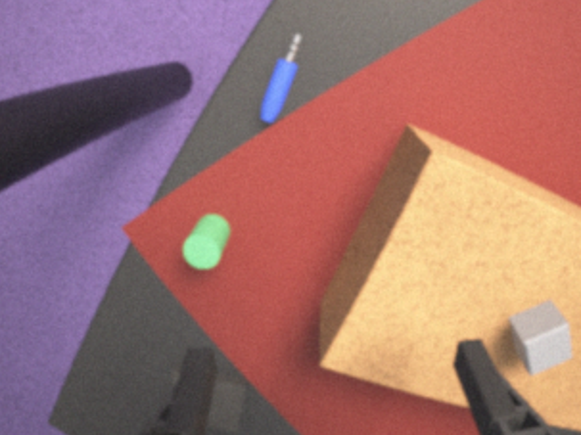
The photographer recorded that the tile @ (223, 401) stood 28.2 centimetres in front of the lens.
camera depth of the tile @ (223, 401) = 28.2 centimetres.
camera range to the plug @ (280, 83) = 20.3 centimetres.
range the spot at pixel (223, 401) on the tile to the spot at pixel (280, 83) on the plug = 20 centimetres.
